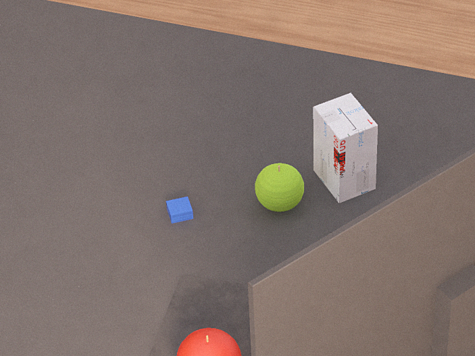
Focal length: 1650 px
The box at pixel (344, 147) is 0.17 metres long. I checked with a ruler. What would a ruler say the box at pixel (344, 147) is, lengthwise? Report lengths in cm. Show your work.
True size = 17.0 cm, as given
So the length is 17.0 cm.
